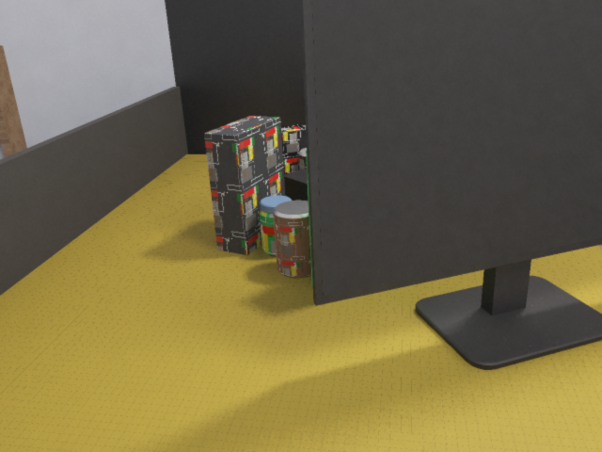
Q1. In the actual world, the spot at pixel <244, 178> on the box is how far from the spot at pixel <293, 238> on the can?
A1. around 5.9 in

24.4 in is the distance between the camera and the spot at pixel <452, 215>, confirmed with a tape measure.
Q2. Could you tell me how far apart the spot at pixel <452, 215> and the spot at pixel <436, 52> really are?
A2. around 7 in

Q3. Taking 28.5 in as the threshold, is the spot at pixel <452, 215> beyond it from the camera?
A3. nope

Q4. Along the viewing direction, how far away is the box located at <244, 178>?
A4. around 34.8 in

